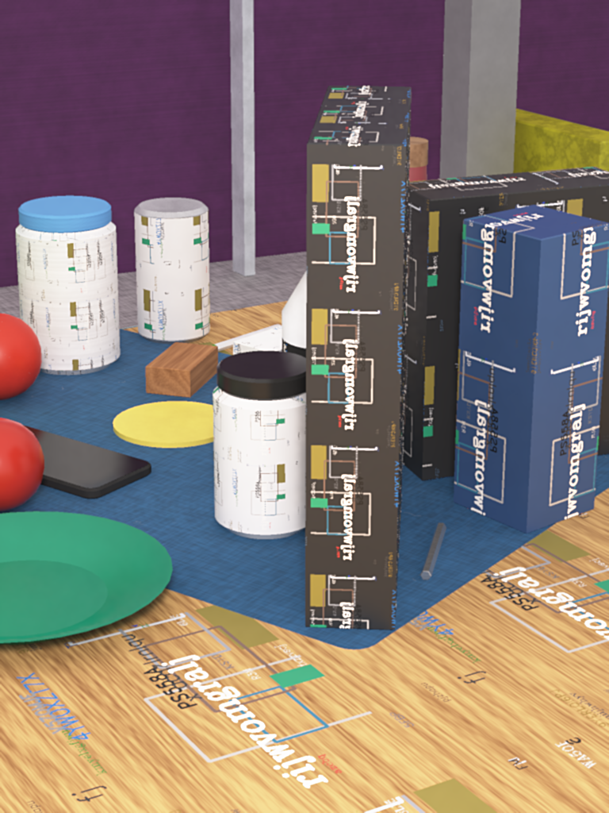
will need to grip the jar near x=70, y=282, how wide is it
About 0.08 m
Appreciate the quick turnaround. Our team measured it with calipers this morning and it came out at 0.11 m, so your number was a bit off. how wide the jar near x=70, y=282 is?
0.11 m
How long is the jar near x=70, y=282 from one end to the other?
About 0.21 m
